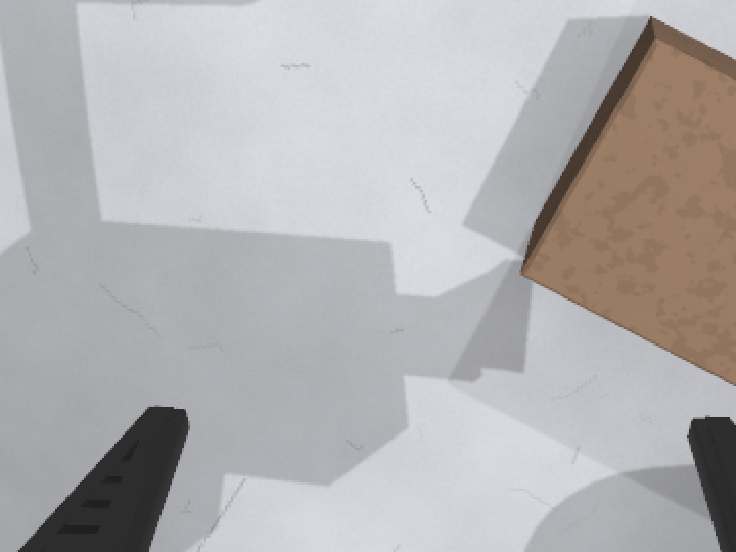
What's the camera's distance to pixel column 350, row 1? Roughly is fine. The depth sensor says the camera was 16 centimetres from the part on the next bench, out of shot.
Relative to the camera, pixel column 350, row 1 sits at a depth of 17 centimetres.
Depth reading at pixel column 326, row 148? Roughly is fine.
The camera is separated from pixel column 326, row 148 by 19 centimetres.
